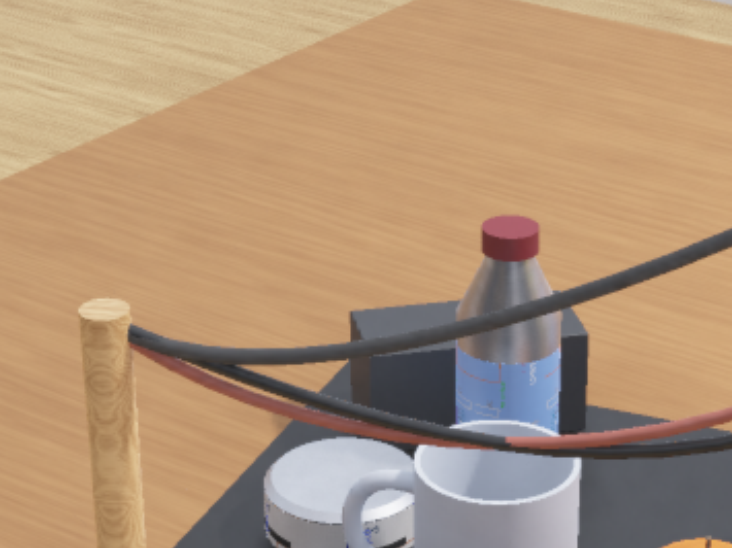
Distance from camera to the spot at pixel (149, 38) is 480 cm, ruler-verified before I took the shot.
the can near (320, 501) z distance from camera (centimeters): 136
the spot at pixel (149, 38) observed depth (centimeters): 480
